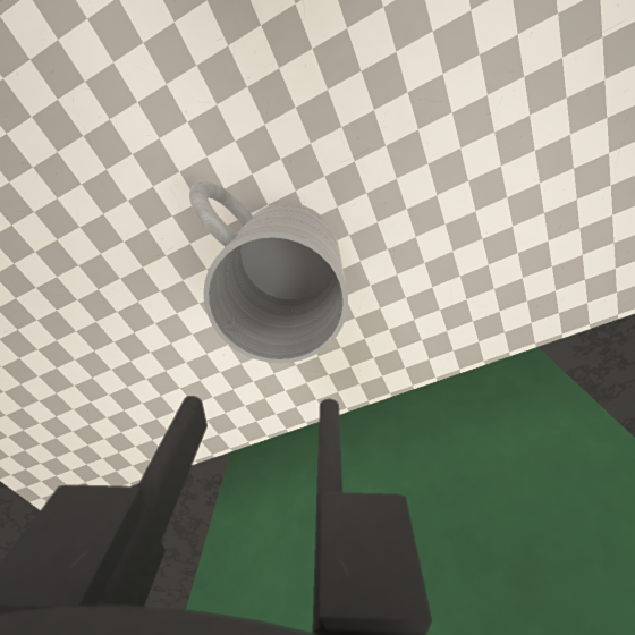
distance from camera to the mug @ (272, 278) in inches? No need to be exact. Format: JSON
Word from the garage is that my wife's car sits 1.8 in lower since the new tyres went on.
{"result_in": 11}
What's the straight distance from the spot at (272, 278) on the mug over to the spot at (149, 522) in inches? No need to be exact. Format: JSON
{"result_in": 9}
